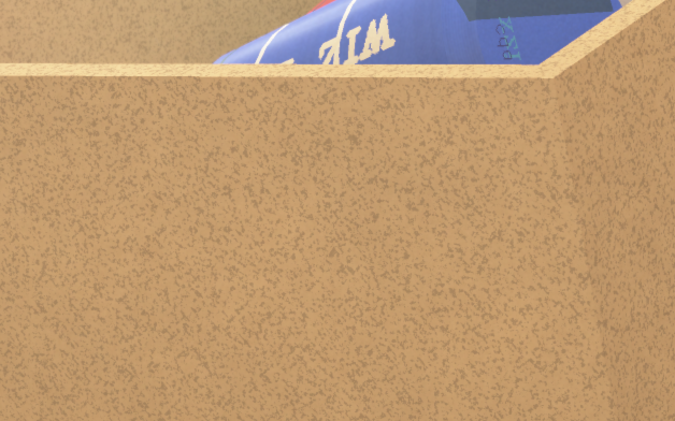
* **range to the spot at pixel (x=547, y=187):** 864 mm
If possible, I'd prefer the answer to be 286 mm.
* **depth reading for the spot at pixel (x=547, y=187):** 864 mm
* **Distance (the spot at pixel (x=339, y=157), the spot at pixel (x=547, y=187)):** 57 mm
